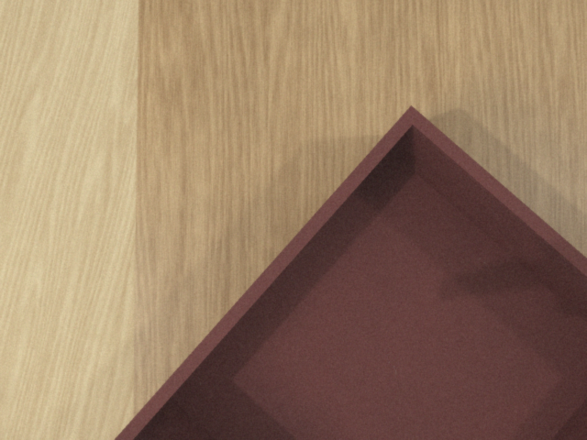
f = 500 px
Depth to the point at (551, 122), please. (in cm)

32.2

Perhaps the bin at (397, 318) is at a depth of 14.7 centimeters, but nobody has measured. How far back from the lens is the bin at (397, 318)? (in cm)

31.5

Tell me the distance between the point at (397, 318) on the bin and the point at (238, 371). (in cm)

10.6

